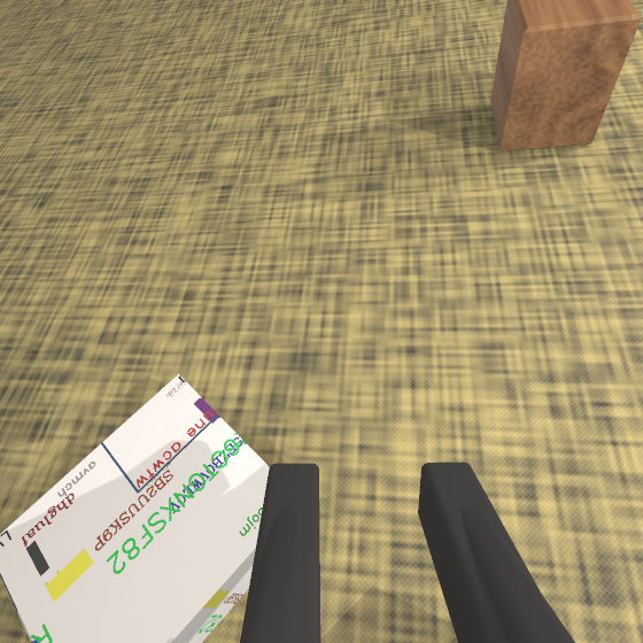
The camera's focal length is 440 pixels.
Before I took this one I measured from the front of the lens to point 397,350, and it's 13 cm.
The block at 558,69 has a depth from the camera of 14.1 cm.
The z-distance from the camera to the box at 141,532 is 9.5 cm.
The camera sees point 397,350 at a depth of 13 cm.
